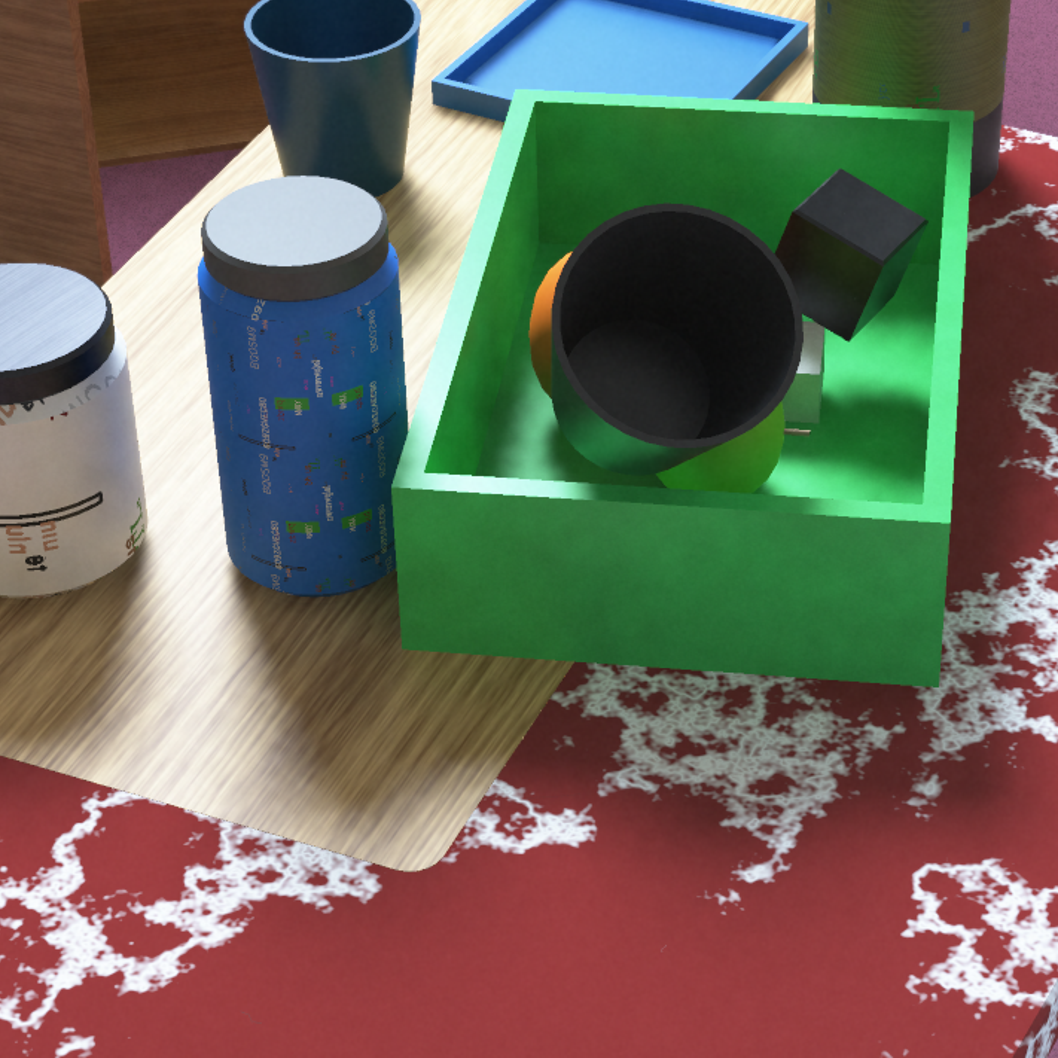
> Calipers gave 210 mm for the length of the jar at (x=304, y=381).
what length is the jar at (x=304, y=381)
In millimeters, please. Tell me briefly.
The true length of the jar at (x=304, y=381), not its pixel size, is 210 mm.
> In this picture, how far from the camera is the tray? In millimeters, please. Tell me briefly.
In camera coordinates, the tray has a depth of 1976 mm.
